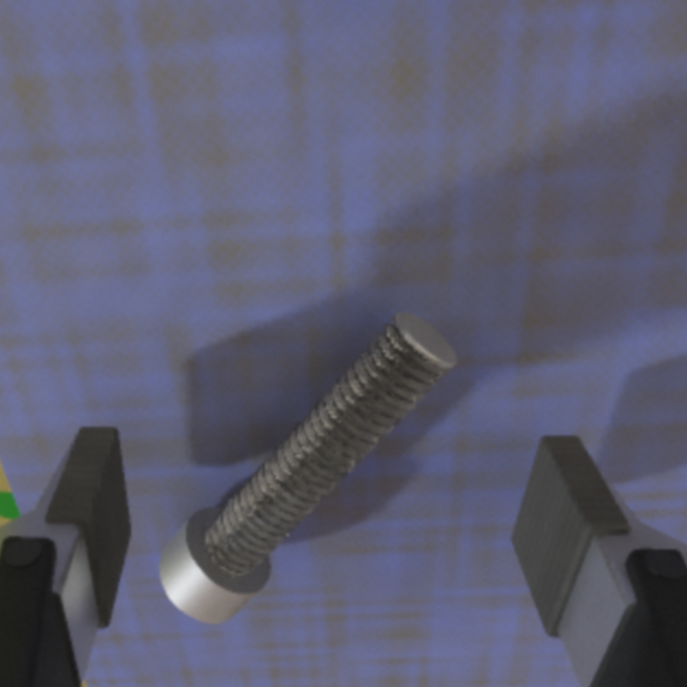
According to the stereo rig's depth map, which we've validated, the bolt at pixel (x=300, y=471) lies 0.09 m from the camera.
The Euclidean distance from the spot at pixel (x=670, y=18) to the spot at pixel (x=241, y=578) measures 0.09 m.
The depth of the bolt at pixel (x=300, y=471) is 0.09 m.
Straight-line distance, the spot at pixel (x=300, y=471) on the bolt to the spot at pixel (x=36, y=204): 0.05 m.
